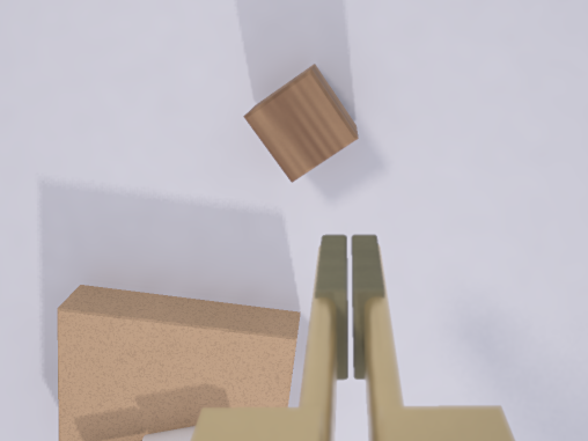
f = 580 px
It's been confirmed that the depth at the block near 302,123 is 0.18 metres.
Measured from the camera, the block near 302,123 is 0.18 metres away.
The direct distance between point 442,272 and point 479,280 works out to 0.015 metres.
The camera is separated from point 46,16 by 0.201 metres.
